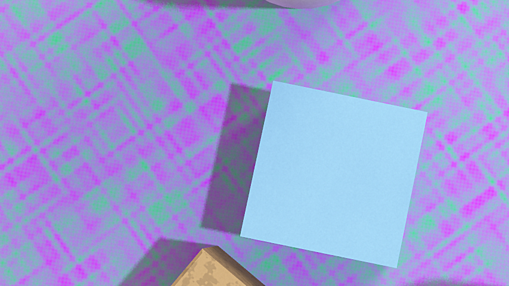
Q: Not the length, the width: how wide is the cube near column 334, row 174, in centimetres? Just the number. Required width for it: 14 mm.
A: 4.1
